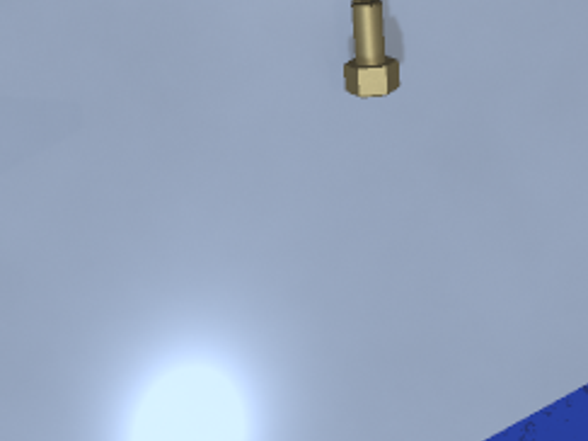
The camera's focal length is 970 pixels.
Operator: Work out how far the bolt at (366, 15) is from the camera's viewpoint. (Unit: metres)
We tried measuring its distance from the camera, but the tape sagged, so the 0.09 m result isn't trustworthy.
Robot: around 0.24 m
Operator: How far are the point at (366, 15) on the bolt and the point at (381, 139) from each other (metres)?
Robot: around 0.04 m
